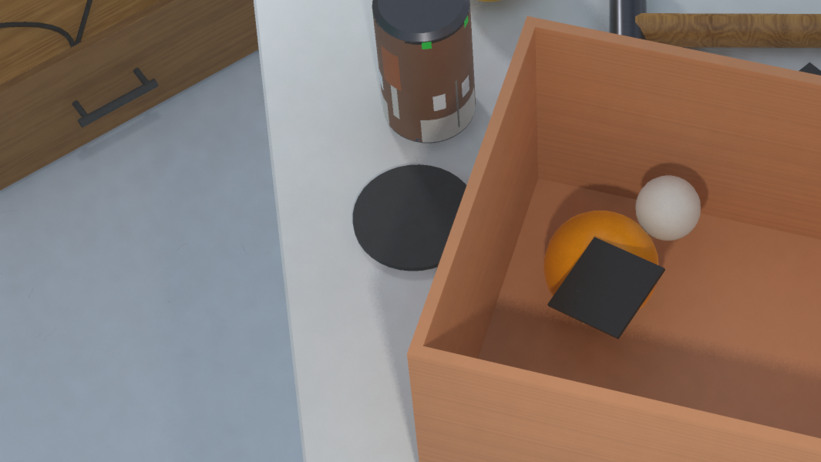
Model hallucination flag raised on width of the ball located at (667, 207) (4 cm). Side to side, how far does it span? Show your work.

Depth ≈ 149.2 cm
Opposite edges: (645, 185), (691, 230)
Apparent size = √((691 - 645)² + (230 - 185)²) = 64 px
Focal length ≈ 2290 px
Physical size = depth × apparent size / focal length = 149.2 × 64 / 2290 = 4.2 cm
